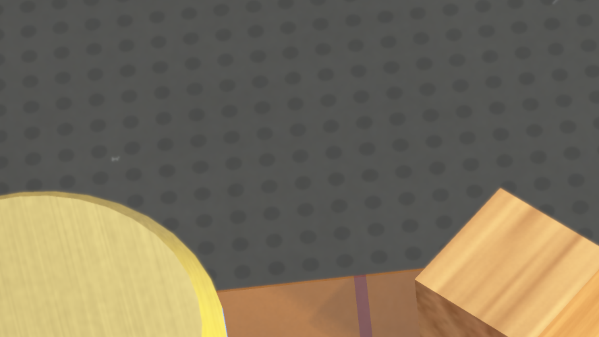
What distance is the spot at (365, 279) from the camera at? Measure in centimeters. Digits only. 76.8
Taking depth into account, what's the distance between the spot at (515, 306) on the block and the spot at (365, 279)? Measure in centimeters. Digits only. 5.3
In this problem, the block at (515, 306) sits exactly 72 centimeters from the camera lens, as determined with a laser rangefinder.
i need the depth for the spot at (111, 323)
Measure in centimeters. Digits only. 62.7
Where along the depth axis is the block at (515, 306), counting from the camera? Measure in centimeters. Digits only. 72
